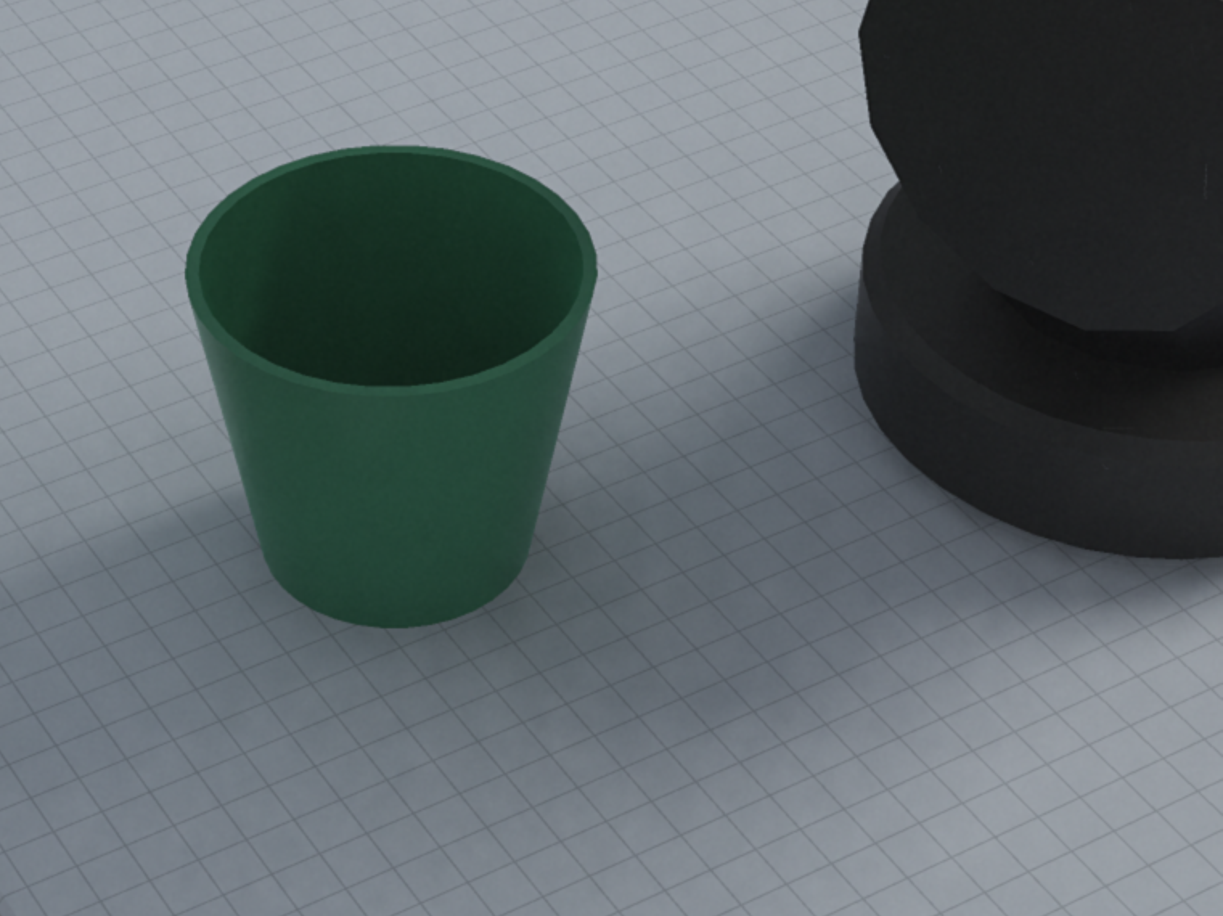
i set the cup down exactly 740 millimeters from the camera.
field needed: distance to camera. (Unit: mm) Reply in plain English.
I'll go with the given 740 millimeters.
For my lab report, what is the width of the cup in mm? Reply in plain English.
78 millimeters wide.
